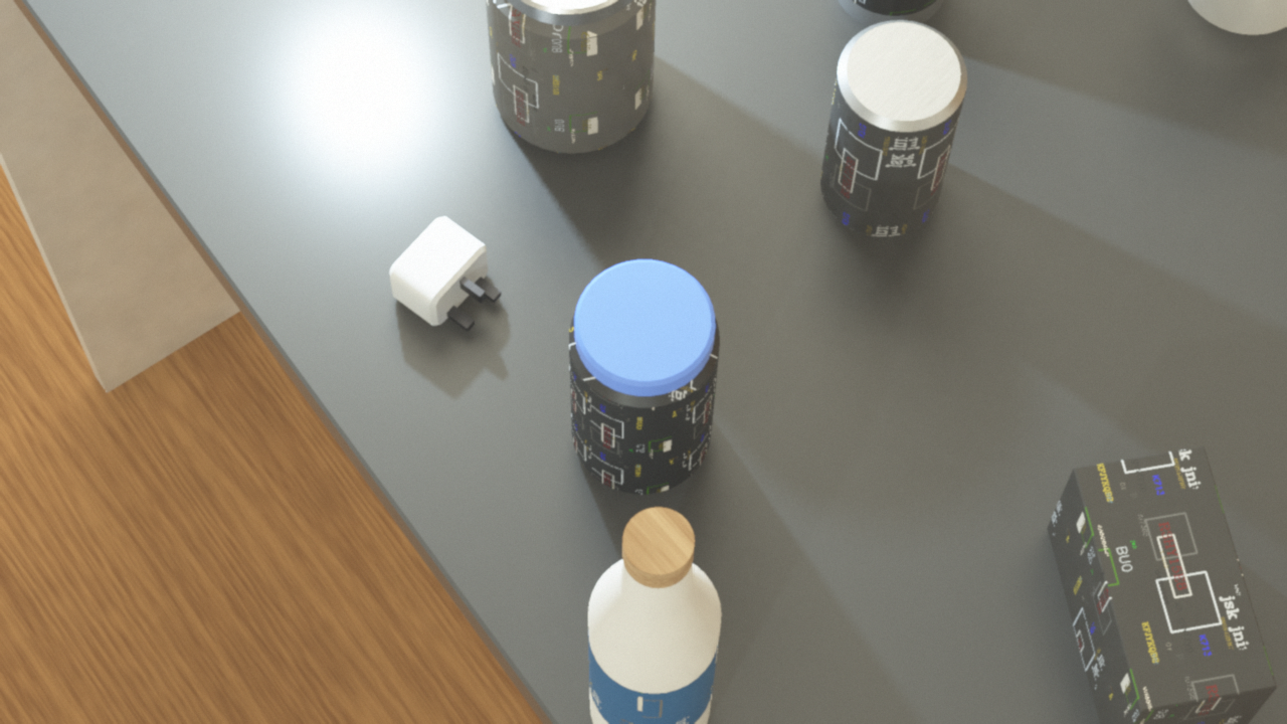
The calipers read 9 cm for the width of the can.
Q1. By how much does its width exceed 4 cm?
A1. 5 cm.

